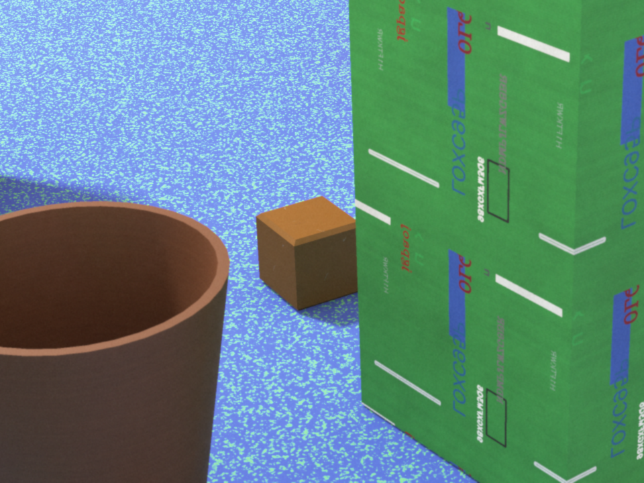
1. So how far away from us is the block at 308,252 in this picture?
about 55.9 centimetres
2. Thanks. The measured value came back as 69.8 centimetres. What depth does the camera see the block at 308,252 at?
69.8 centimetres
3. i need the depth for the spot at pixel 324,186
about 81.3 centimetres
